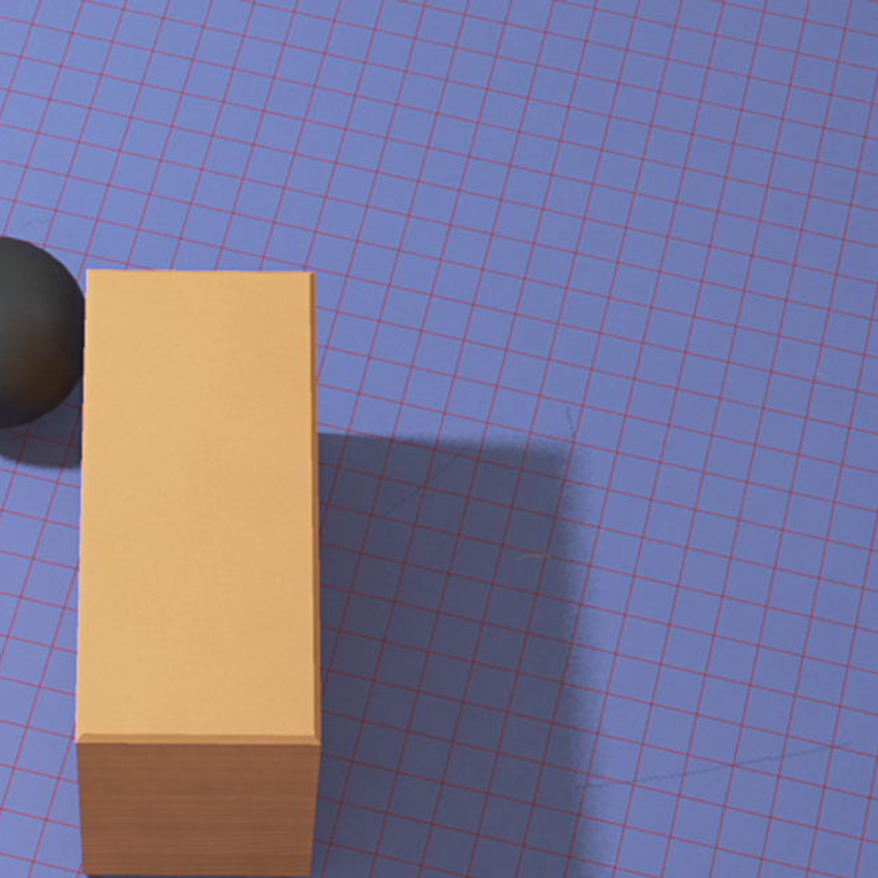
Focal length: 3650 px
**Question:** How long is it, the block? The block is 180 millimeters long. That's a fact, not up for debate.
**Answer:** 180 millimeters.

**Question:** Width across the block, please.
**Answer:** 68 millimeters.

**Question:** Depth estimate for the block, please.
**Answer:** 1040 millimeters.

